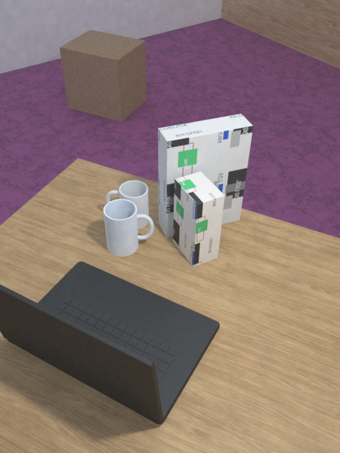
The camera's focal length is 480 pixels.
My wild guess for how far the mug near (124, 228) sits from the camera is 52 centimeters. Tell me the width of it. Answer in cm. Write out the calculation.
Distance from the camera ≈ 105.7 cm
Endpoints: (105, 229), (153, 224)
Size in pixels = √((153 − 105)² + (229 − 224)²) = 48 px
Actual size = distance from the camera × size in pixels / focal length = 105.7 × 48 / 480 = 10.6 cm
